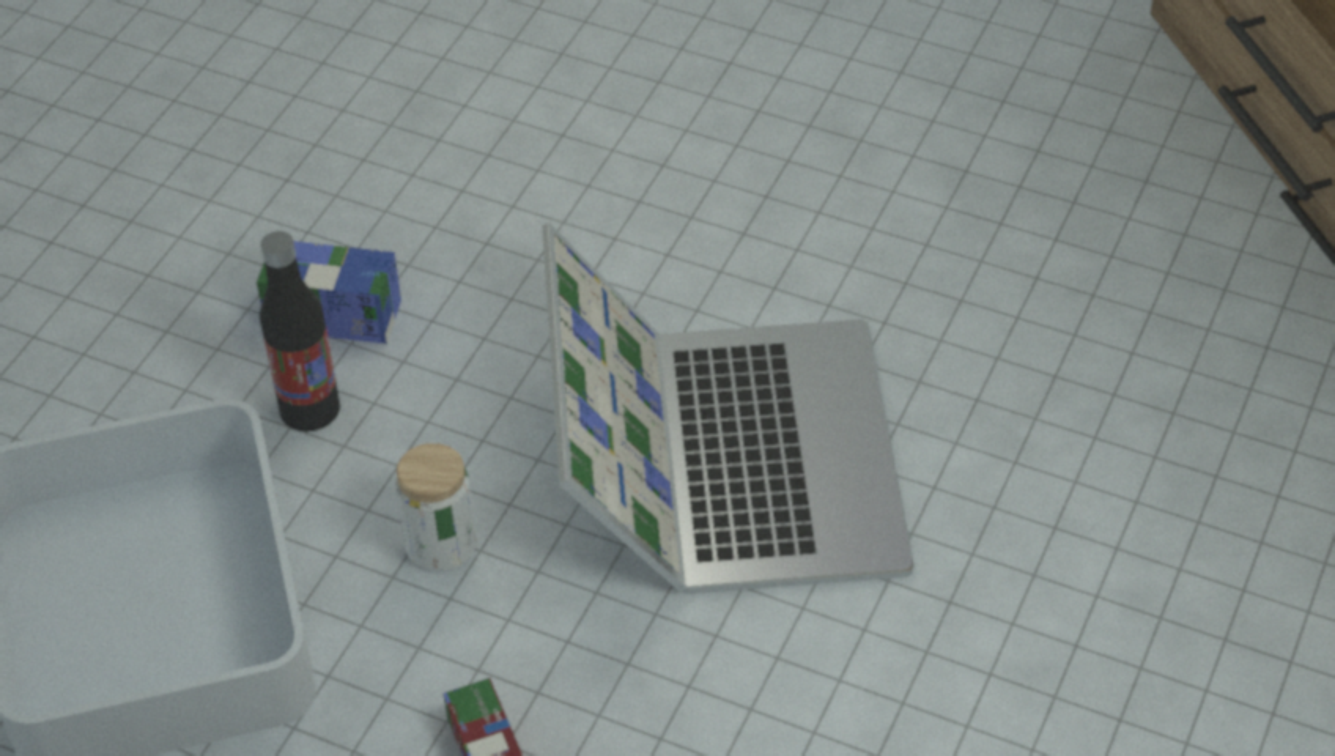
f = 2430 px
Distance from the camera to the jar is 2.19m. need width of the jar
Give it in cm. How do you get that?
Distance from the camera = 219.0 cm (from the question)
Edge pixels: (400, 511), (470, 502)
Size in the image = √((470 − 400)² + (511 − 502)²) = 71 px
Real size = distance from the camera × size in the image / focal length = 219.0 × 71 / 2430 = 6.4 cm
